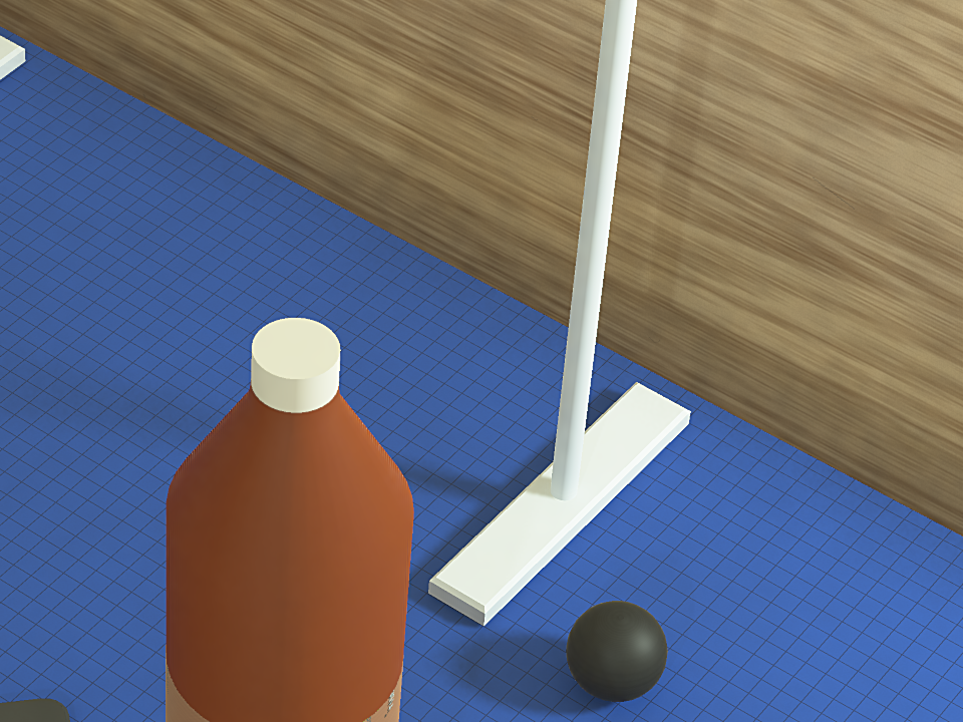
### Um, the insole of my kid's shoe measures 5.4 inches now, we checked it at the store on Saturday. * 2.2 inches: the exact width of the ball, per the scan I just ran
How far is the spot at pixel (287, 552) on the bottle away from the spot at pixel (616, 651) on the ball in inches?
15.1 inches

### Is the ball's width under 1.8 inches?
Nope

